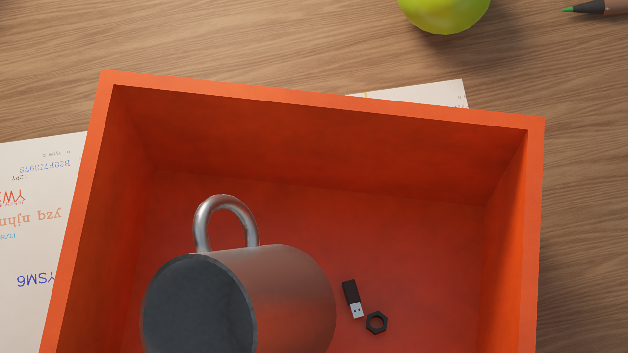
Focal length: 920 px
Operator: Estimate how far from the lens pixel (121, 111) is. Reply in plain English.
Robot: Looks like 64.9 cm.
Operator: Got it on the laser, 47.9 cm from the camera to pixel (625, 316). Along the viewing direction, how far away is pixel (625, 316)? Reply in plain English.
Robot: That's 47.9 cm.
